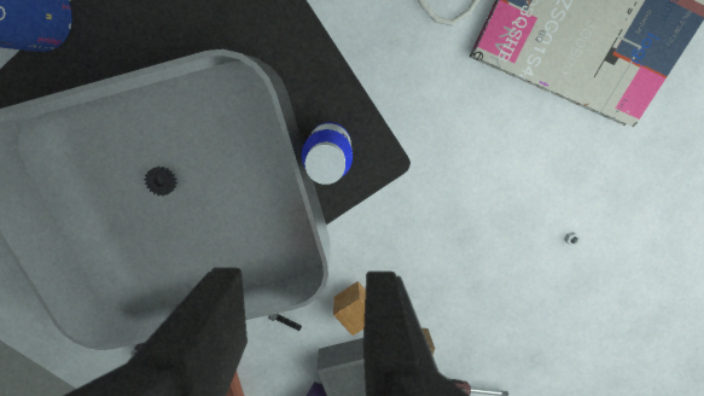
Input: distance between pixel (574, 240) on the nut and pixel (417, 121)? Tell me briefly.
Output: Estimated: 8.9 in.
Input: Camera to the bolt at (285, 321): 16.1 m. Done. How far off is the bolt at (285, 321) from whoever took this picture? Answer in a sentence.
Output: Roughly 16.1 in. The 16.1 m figure must have the wrong number or unit.
